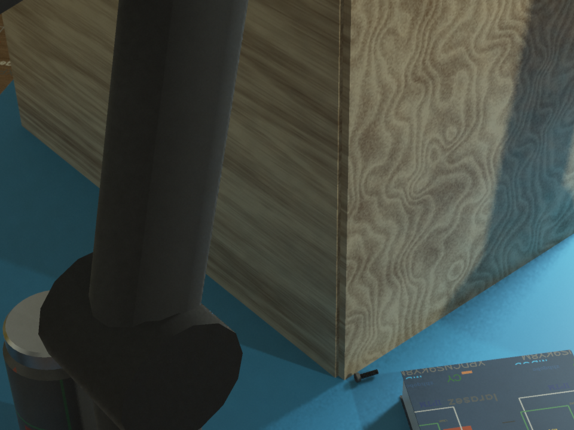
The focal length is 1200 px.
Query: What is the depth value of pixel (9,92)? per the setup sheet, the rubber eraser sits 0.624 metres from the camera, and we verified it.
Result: 1.269 metres
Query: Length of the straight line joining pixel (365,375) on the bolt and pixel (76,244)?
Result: 0.3 metres
